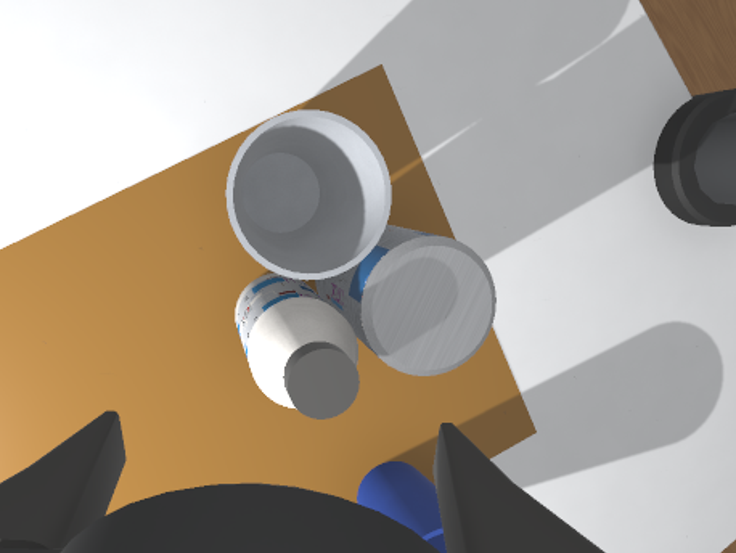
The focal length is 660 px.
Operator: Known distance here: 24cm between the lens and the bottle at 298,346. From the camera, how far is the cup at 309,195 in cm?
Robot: 34.2cm
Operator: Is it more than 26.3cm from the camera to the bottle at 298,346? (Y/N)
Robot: N
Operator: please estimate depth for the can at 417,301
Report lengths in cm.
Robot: 25.7cm
